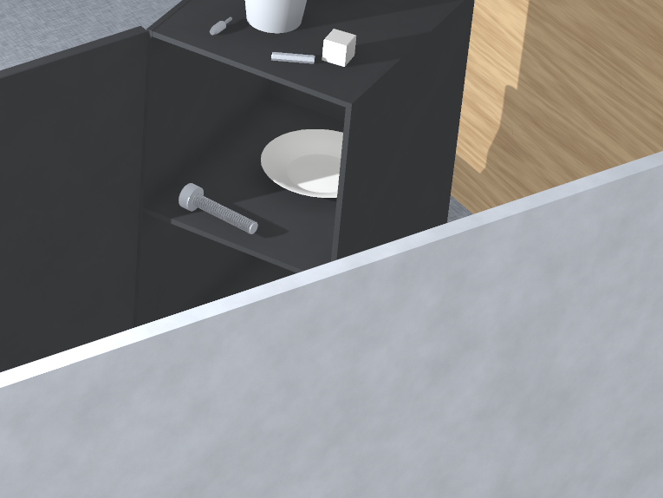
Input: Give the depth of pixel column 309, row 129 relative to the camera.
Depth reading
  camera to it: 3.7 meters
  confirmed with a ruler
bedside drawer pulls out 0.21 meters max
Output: It's 3.7 meters.
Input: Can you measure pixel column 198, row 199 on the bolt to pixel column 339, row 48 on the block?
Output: Straight line: 0.29 meters.
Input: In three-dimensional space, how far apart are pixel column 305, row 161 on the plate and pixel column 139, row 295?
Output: It comes to 0.26 meters.
